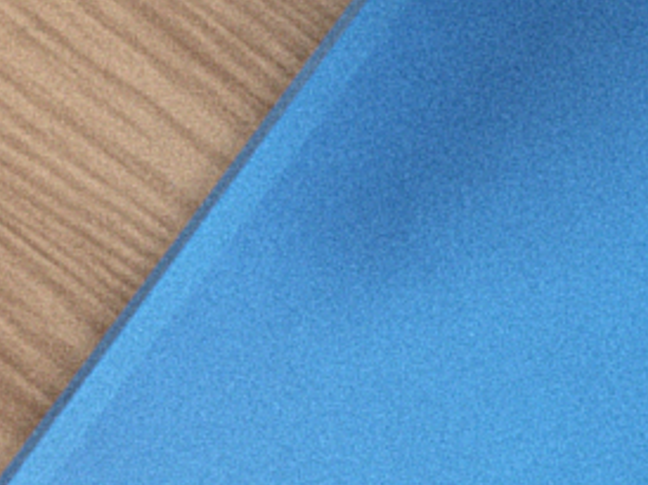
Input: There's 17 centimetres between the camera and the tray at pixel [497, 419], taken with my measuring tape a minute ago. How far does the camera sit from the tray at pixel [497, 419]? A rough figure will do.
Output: 17 centimetres
